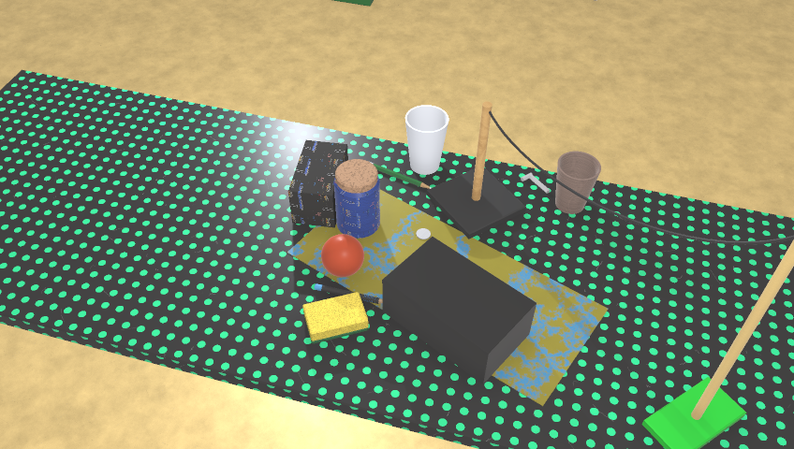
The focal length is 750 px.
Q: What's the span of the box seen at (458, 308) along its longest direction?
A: 0.202 metres.
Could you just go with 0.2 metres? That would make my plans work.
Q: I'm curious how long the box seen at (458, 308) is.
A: 0.202 metres.
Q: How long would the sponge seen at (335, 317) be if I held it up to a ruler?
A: 0.087 metres.
